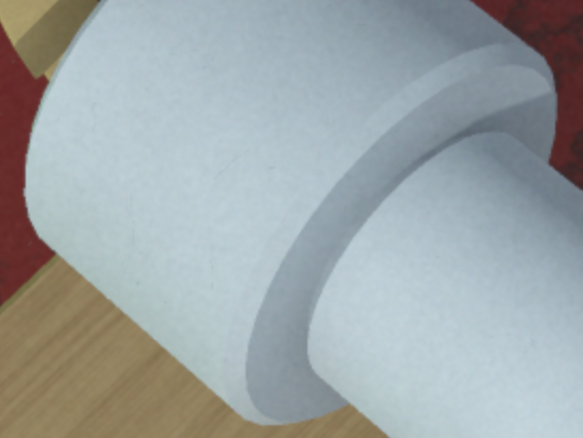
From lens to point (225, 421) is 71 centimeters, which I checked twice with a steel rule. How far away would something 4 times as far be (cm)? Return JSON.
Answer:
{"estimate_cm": 284}
